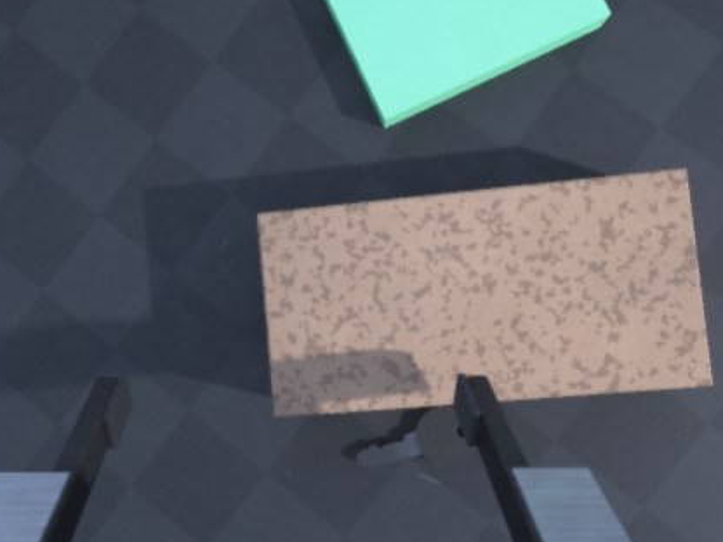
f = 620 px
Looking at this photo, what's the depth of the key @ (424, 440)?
0.196 m
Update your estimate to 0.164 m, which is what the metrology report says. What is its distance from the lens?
0.164 m
